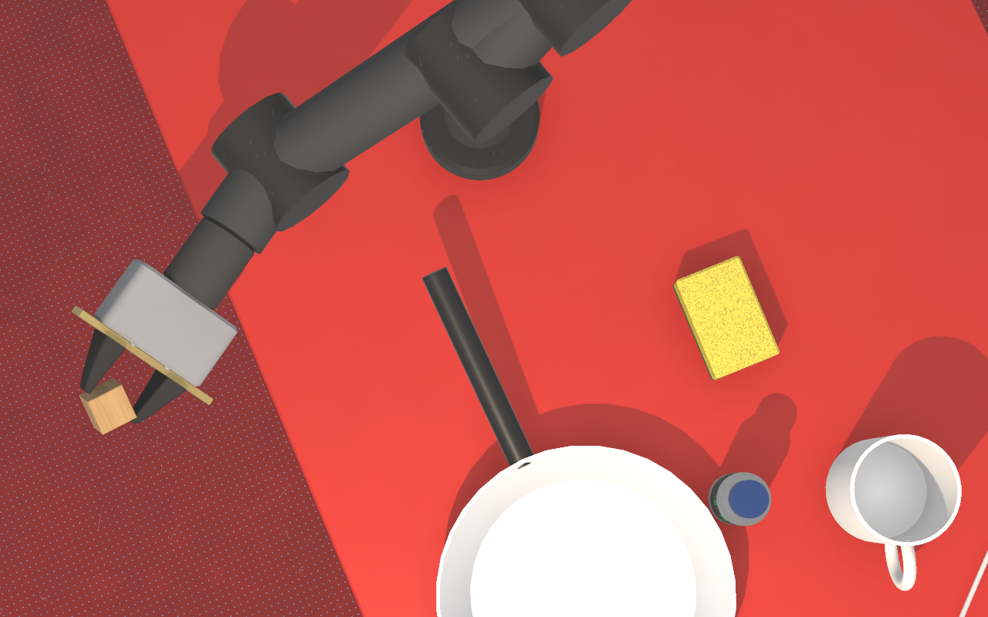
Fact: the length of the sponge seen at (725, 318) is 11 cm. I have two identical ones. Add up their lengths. 22 cm
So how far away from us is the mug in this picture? 182 cm
